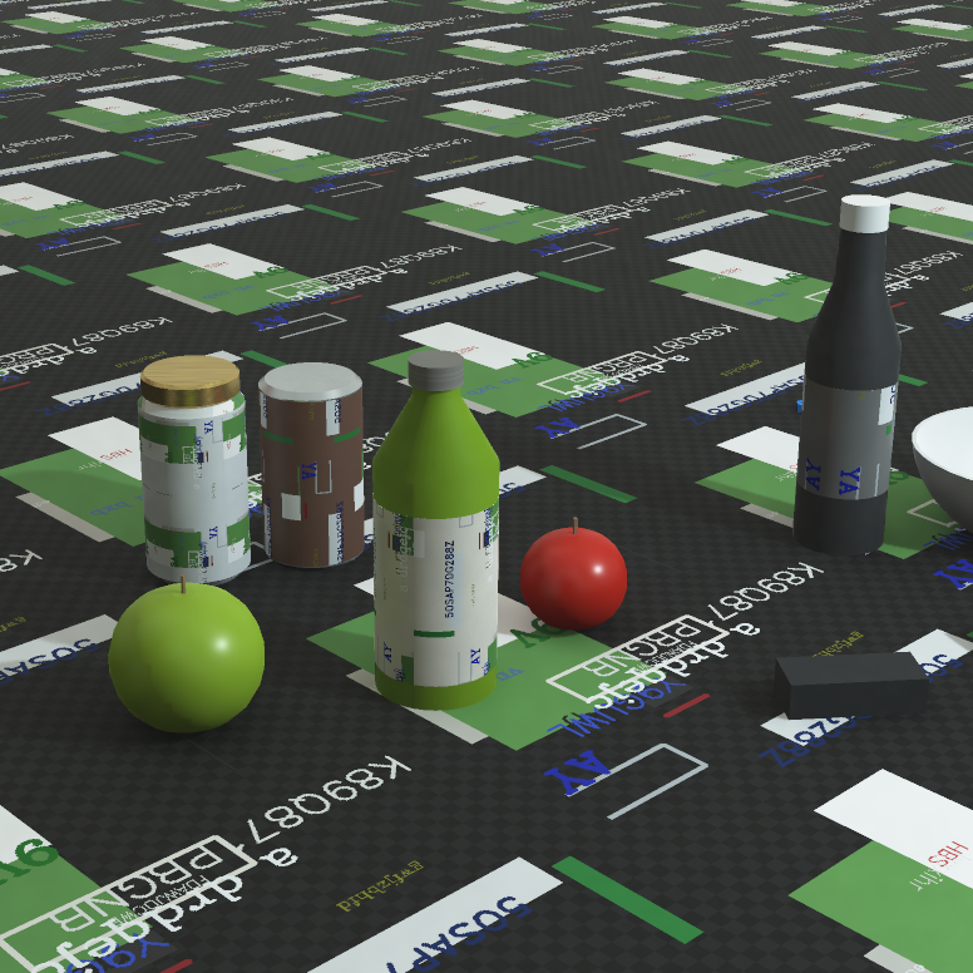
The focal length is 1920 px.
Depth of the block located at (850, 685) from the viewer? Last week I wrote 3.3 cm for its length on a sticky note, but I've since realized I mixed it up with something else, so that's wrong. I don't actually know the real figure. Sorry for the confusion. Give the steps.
Actual span ≈ 8.4 cm
Endpoints: (774, 689), (928, 682)
Apparent span = √((928 - 774)² + (689 - 682)²) = 154 px
Depth = focal length · actual span / apparent span = 1920 · 8.4 / 154 = 104.7 cm
